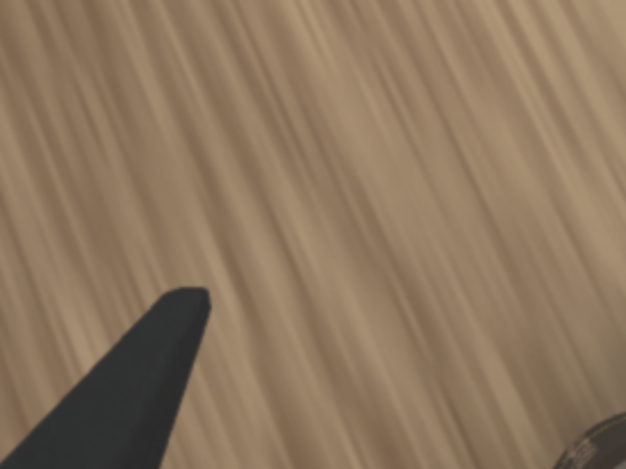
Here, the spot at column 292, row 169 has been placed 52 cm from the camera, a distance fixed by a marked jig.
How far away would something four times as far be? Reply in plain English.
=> It works out to 208 cm.
